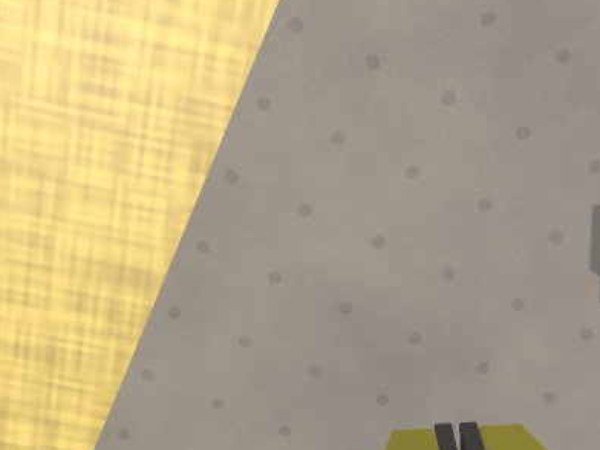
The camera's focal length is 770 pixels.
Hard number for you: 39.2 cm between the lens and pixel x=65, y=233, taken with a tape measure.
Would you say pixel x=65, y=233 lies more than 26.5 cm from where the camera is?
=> Yes
